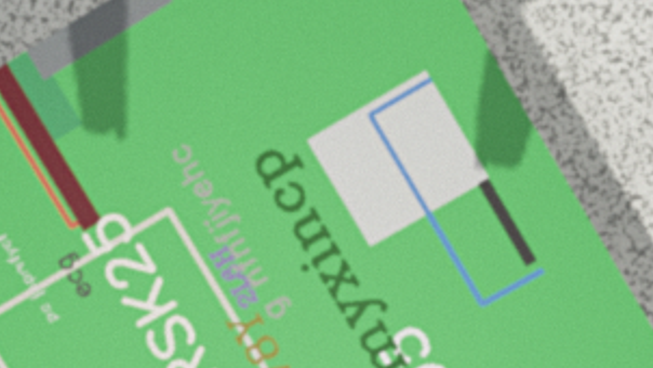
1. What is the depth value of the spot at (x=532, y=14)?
I'd say 18.7 centimetres.
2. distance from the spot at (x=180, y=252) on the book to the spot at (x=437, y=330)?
Roughly 6 centimetres in a straight line.
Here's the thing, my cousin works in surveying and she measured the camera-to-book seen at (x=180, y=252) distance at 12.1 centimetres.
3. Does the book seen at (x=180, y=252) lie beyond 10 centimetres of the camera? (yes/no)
Yes.
